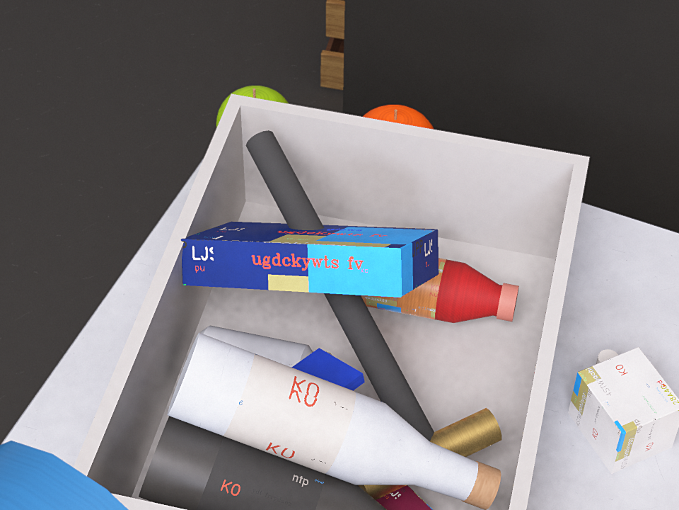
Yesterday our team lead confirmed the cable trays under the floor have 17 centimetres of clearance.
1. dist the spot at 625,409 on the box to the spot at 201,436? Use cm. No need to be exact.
32
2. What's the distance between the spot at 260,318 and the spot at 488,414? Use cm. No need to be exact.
23
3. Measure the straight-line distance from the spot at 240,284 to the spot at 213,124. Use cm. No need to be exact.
163
